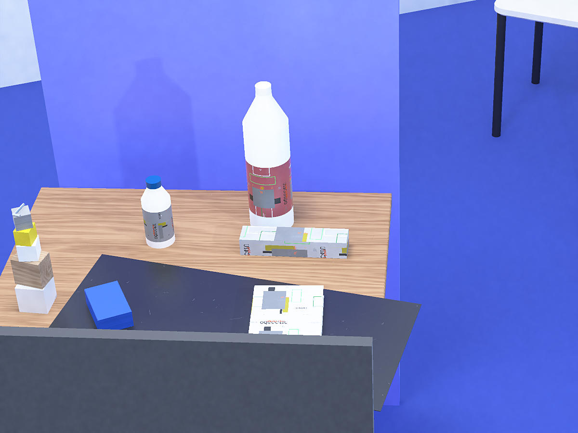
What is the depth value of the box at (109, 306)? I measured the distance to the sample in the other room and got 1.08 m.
About 2.43 m
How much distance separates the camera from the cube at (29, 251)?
About 2.42 m
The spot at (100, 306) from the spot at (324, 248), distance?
About 0.44 m
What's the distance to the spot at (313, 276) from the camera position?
About 2.54 m
